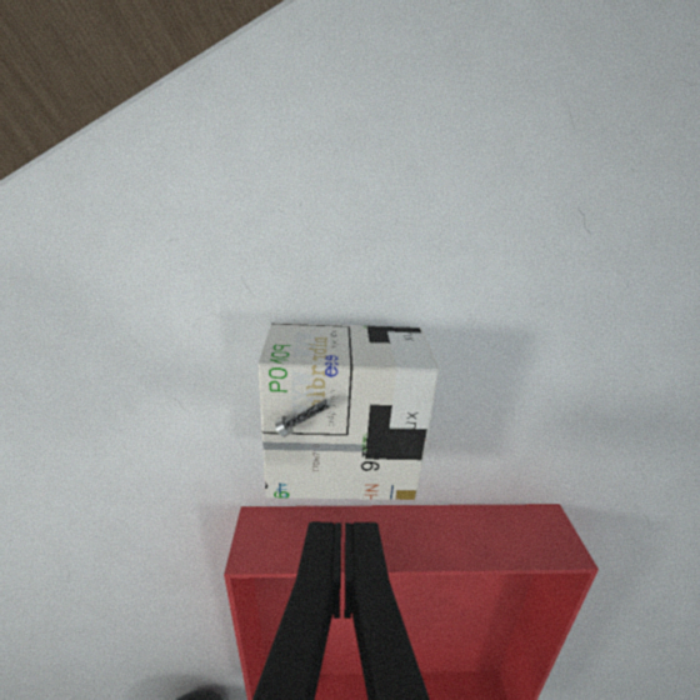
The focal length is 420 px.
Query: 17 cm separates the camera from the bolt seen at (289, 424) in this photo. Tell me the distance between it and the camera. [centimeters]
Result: The depth is 17 cm.
